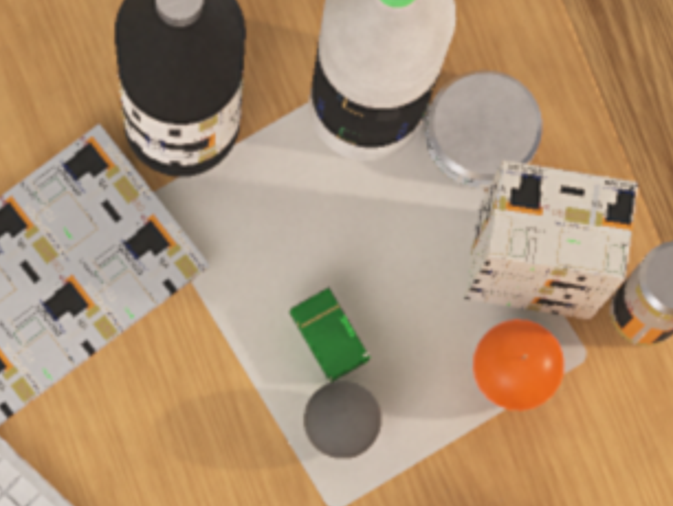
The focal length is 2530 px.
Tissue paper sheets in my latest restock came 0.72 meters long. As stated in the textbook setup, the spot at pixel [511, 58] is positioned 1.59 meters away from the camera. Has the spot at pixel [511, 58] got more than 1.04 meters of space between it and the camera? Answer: Yes
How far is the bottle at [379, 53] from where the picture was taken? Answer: 1.37 meters
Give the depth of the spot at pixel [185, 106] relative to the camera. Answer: 1.4 meters
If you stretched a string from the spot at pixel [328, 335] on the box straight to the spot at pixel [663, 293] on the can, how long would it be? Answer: 0.21 meters
